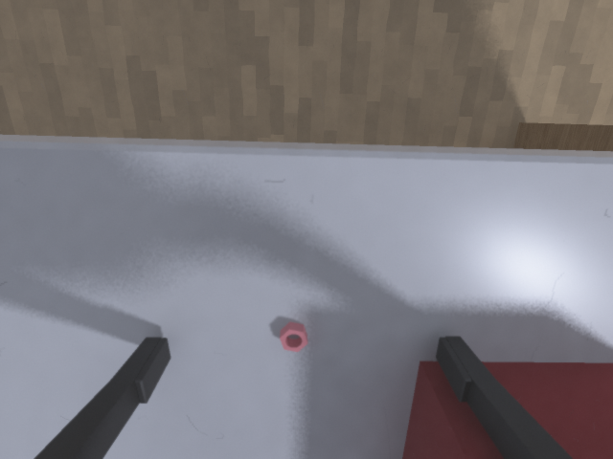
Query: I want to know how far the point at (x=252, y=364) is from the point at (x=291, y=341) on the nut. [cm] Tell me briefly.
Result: My estimate is 2 centimeters.
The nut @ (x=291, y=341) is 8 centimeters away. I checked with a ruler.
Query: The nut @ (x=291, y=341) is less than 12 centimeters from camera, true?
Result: Yep
